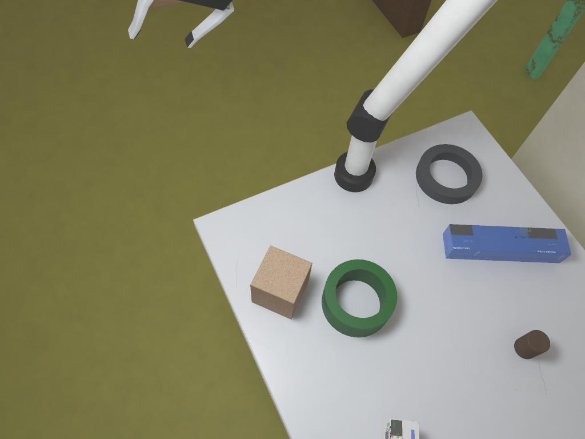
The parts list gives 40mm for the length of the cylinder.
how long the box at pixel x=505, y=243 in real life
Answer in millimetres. 156mm
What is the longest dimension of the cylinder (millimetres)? 40mm
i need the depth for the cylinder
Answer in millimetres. 568mm
